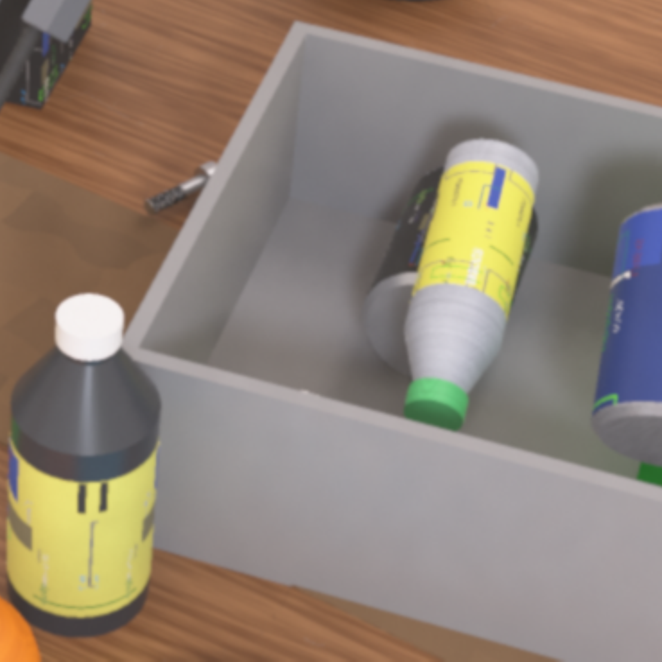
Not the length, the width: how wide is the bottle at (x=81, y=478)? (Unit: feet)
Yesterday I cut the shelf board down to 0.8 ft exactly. 0.2
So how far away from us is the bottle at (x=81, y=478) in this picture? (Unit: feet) 3.9
